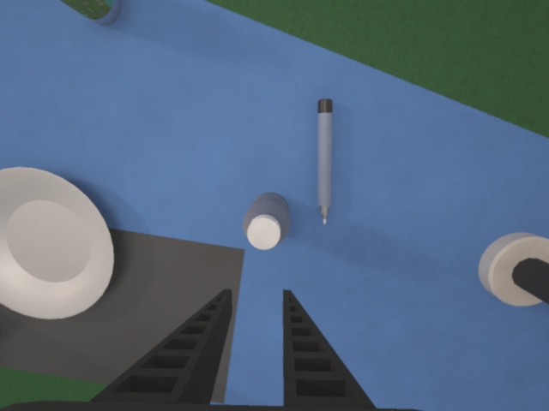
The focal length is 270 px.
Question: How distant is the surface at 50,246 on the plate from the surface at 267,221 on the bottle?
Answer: approx 0.317 m

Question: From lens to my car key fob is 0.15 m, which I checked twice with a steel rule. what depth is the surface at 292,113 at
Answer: It's 0.319 m away.

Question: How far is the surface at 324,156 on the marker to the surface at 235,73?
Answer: I'd say 0.14 m.

